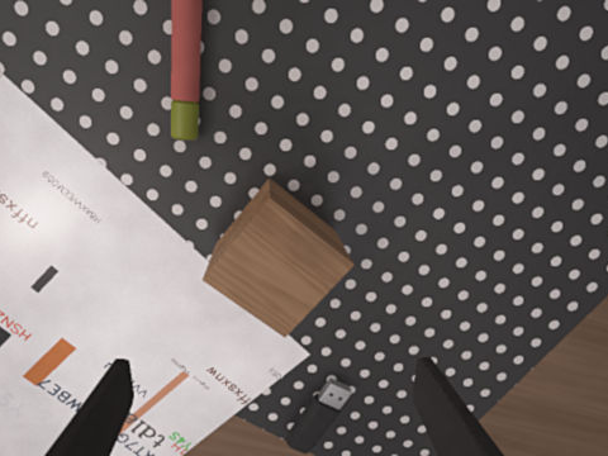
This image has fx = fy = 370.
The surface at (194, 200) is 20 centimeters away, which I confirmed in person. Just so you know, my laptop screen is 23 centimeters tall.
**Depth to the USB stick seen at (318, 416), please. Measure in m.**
The depth is 0.239 m.

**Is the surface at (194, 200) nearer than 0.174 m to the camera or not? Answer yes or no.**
No.

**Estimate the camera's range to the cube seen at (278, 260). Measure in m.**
The depth is 0.163 m.

